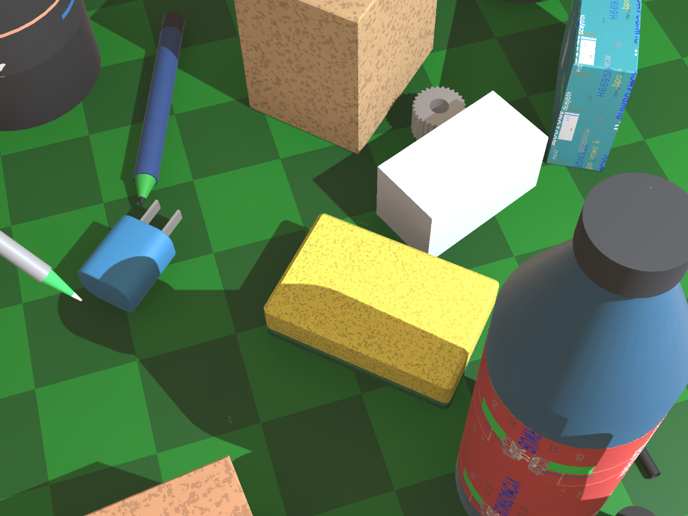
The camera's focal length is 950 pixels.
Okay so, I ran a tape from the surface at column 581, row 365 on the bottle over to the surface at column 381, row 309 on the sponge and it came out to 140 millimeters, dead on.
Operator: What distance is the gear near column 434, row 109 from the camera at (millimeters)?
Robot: The camera is 426 millimeters from the gear near column 434, row 109.
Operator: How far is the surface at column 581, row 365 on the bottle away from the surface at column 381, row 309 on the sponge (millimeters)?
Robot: According to the information above, 140 millimeters.
